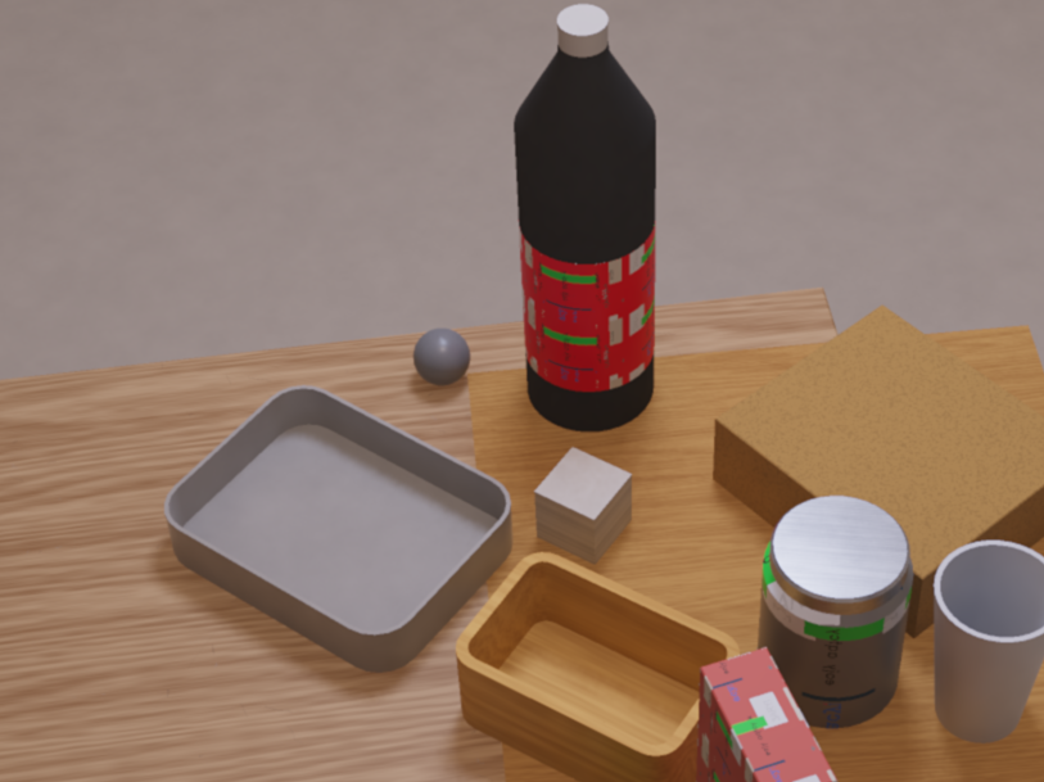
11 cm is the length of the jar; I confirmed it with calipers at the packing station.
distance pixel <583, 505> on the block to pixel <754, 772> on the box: 26 cm
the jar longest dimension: 11 cm
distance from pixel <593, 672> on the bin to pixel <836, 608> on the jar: 14 cm
